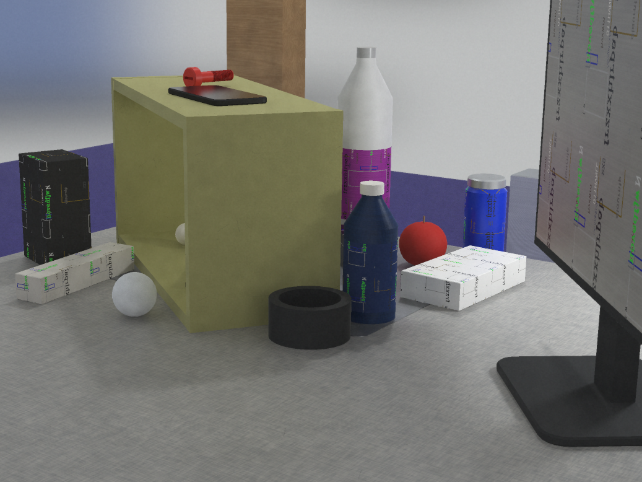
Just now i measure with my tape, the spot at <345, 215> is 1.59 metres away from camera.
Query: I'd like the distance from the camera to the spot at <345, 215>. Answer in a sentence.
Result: The distance from the camera to the spot at <345, 215> is 1.59 metres.
